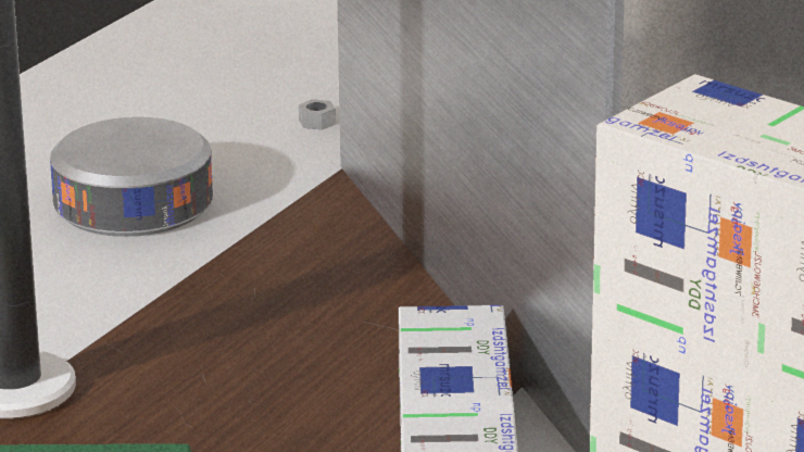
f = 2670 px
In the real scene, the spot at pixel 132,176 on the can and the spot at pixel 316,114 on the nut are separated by 0.17 metres, point to point.
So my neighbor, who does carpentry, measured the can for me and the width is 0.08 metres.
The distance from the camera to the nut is 1.47 metres.
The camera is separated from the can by 1.33 metres.
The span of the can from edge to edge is 0.08 metres.
